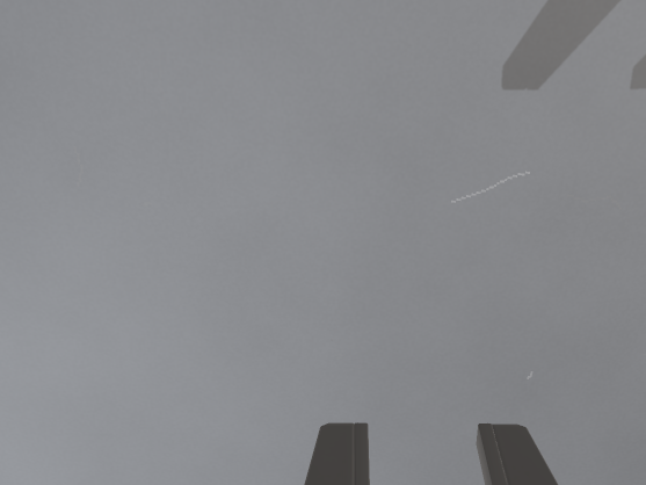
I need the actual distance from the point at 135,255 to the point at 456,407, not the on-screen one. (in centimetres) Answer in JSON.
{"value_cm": 7.7}
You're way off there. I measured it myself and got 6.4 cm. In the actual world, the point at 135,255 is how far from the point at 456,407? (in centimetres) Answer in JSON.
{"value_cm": 6.4}
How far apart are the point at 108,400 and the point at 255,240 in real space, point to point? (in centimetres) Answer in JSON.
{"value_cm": 4.4}
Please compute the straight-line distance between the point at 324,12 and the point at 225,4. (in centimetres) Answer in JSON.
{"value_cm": 1.4}
